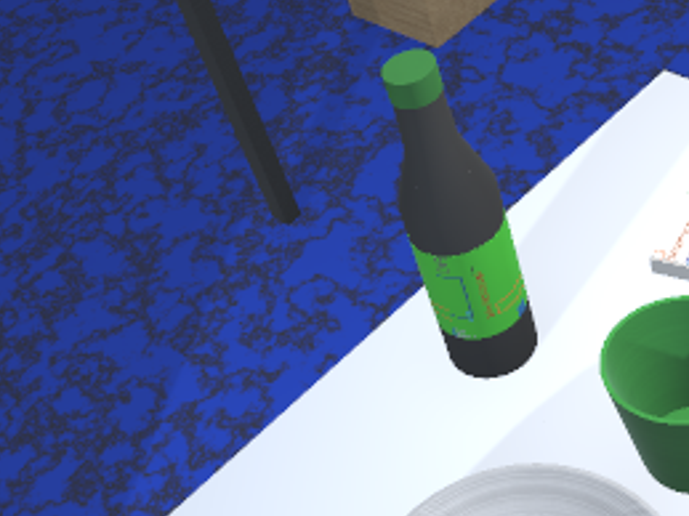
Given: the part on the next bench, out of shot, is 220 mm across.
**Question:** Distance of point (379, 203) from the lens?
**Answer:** Looks like 2149 mm.

